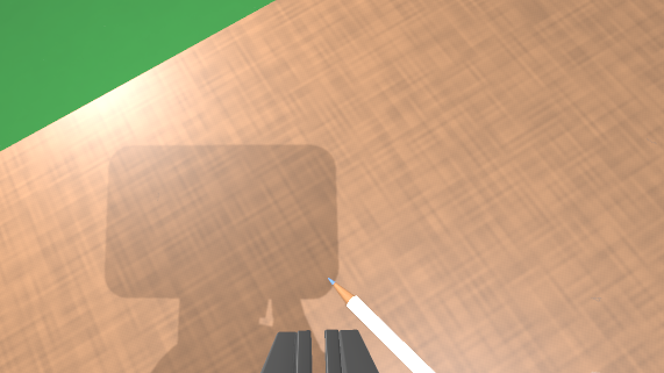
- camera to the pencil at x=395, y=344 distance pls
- 12.6 inches
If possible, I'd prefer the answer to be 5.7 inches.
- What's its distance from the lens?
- 12.6 inches
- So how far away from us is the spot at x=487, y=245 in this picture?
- 13.5 inches
